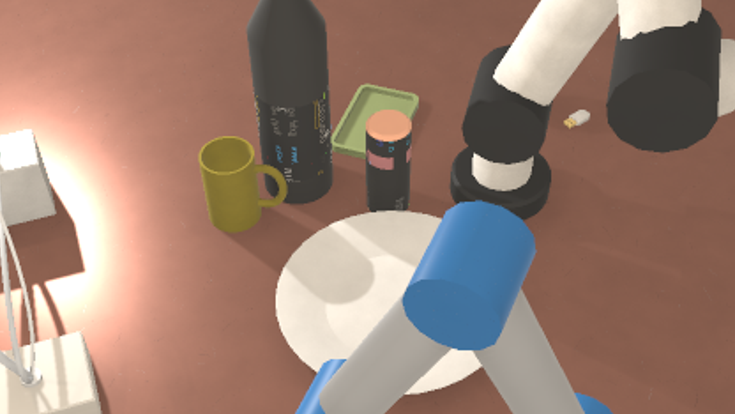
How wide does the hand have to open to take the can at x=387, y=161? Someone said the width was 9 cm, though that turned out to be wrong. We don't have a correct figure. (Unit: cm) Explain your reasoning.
Distance from the camera ≈ 116.8 cm
Edges: (366, 160), (410, 160)
Apparent size = 410 − 366 = 44 px
Focal length ≈ 1010 px
Physical size = distance from the camera × apparent size ÷ focal length = 116.8 × 44 ÷ 1010 = 5.1 cm
